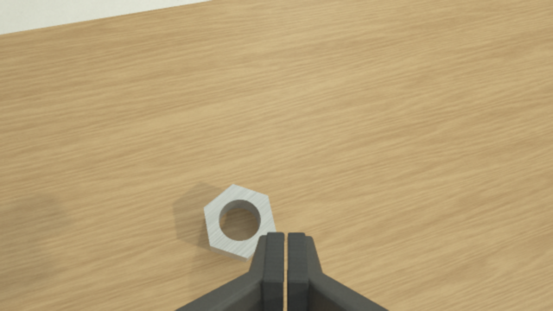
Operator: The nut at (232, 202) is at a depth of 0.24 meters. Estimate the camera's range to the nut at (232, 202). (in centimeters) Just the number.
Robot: 24
